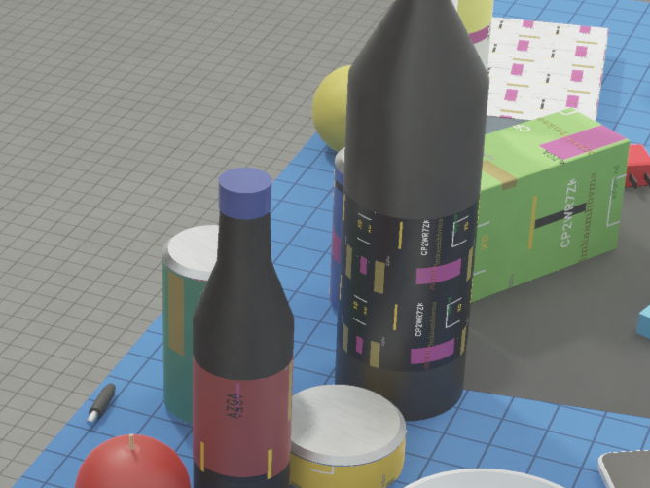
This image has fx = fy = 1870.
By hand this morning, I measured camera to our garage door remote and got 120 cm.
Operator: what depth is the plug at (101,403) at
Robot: approx. 123.8 cm
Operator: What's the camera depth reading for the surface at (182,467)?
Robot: approx. 111.6 cm
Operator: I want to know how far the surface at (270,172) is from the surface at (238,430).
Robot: approx. 177.4 cm
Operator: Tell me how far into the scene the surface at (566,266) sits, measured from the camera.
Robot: approx. 142.5 cm
